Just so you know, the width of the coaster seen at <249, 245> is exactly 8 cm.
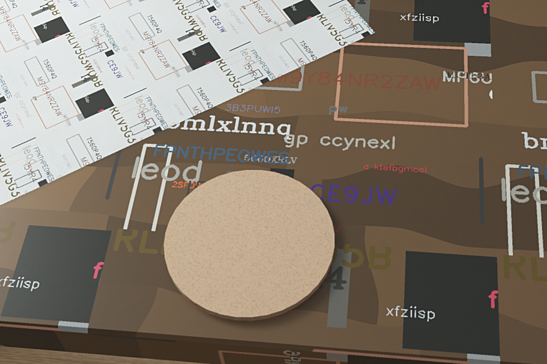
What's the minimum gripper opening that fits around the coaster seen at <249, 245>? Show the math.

Physical size ≈ 8.0 cm (as stated)
No estimate is needed, so the answer is 8.0 cm.
